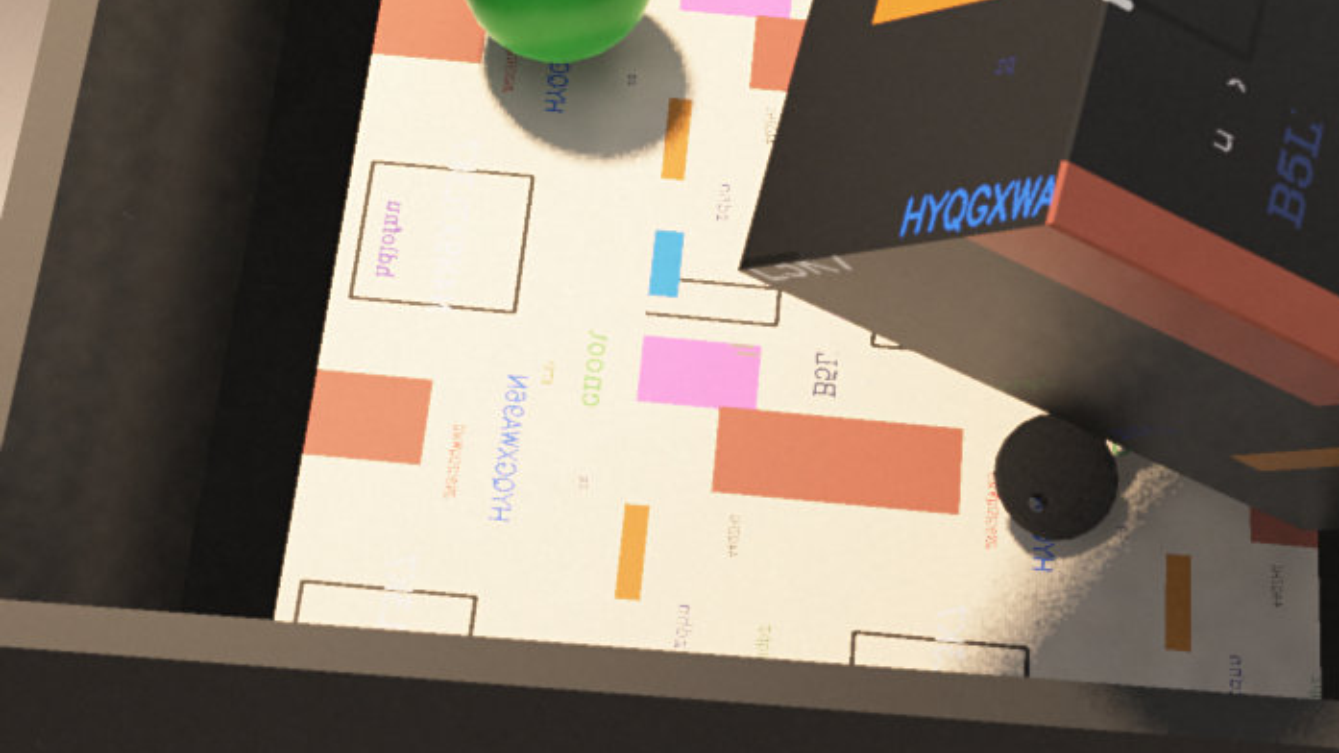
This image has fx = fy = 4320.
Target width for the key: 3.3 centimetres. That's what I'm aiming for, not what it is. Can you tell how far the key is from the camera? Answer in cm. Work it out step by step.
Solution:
Real size ≈ 2.6 cm
Opposite edges: (998, 451), (1111, 508)
Apparent size = √((1111 - 998)² + (508 - 451)²) = 127 px
Distance from the camera = focal length · real size / apparent size = 4320 · 2.6 / 127 = 88.4 cm
